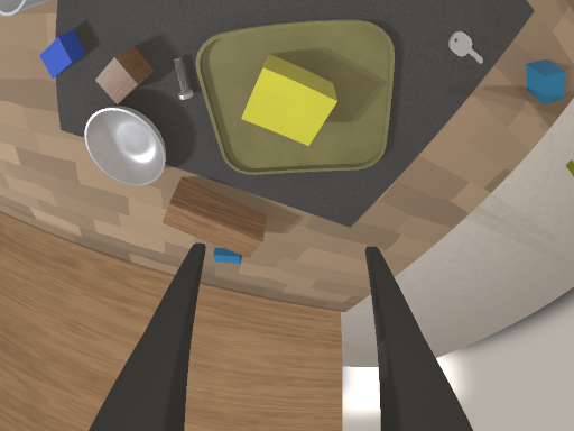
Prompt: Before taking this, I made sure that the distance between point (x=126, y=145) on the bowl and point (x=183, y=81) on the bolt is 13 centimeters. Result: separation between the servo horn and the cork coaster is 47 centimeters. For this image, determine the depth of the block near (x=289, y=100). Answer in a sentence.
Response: The camera is separated from the block near (x=289, y=100) by 21 centimeters.

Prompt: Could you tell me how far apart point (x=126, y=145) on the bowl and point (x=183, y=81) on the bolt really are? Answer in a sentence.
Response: The straight-line distance between point (x=126, y=145) on the bowl and point (x=183, y=81) on the bolt is 13 centimeters.

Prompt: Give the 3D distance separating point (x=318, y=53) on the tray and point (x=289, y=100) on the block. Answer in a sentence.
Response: As the crow flies, point (x=318, y=53) on the tray to point (x=289, y=100) on the block is 6 centimeters.

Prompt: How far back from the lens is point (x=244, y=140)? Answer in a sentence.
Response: The distance between the lens and point (x=244, y=140) is 30 centimeters.

